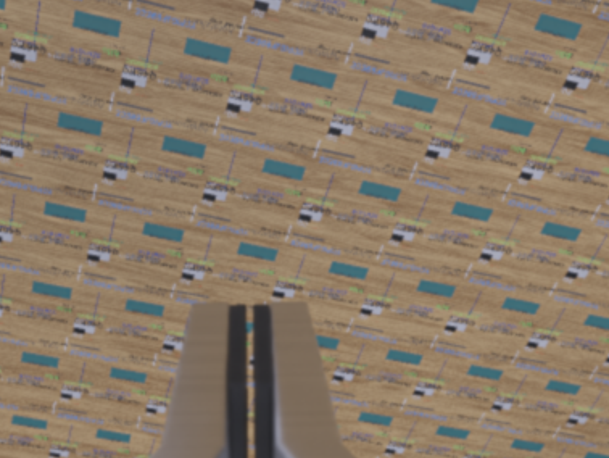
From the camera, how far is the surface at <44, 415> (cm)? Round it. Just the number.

134

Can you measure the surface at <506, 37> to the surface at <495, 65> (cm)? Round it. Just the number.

4

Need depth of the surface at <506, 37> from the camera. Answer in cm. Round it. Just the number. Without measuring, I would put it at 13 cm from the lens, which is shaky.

103

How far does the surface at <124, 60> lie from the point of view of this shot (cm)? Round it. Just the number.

100

